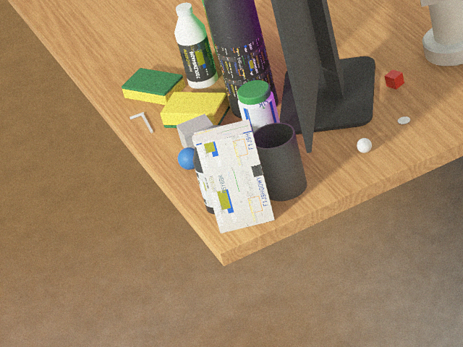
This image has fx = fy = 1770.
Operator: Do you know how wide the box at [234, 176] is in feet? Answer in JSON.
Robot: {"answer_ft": 0.3}
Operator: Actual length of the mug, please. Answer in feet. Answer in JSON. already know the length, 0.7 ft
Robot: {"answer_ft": 0.7}
